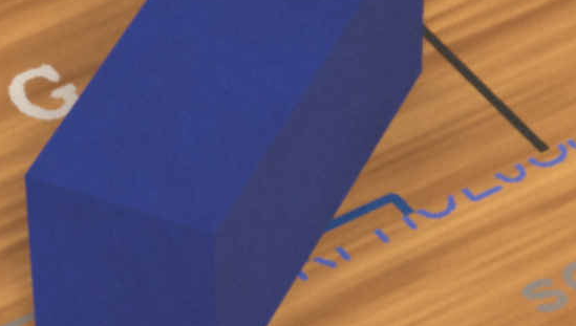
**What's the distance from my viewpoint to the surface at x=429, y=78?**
94 centimetres

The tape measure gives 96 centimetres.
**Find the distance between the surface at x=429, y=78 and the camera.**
96 centimetres

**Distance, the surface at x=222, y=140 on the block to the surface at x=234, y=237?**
2 centimetres

